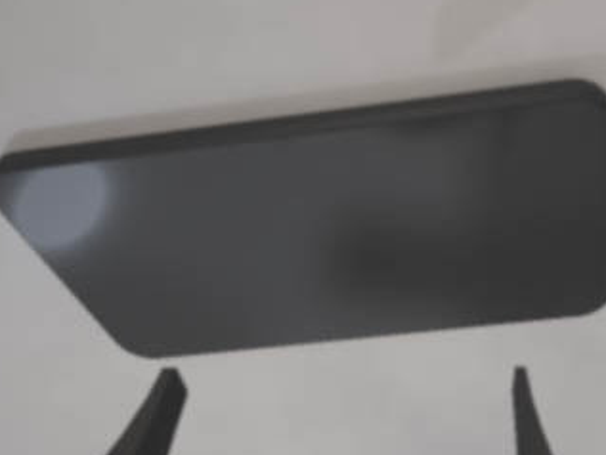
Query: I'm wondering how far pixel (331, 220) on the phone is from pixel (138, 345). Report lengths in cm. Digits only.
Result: 8.5
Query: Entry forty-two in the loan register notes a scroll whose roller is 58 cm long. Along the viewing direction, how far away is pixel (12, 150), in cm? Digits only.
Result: 18.5
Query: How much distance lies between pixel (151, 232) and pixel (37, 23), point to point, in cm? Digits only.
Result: 5.2
